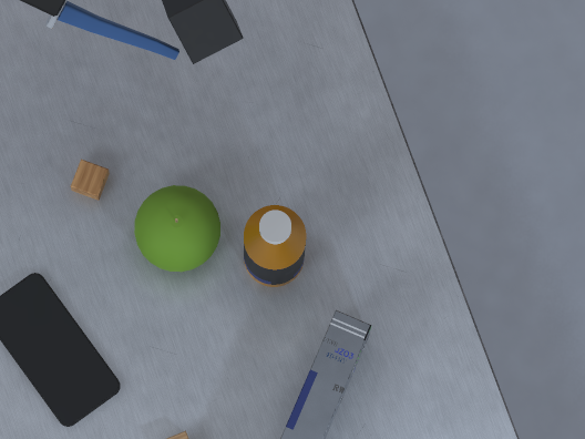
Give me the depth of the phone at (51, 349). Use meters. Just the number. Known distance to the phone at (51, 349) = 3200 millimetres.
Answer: 3.2
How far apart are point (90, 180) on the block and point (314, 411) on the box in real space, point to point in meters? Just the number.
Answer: 0.33
